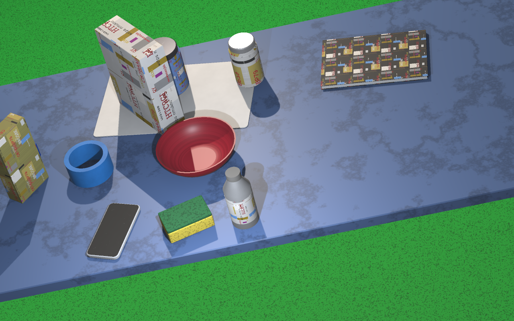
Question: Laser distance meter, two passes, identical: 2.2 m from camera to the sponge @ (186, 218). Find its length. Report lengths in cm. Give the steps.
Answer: Distance: about 220.0 cm (from the question)
Edge pixels: (163, 228), (208, 209)
Size in pixels = sqrt((208 - 163)^2 + (228 - 209)^2) = 49 px
Focal length: about 1300 px
Real size = distance * size in pixels / focal length = 220.0 * 49 / 1300 = 8.3 cm
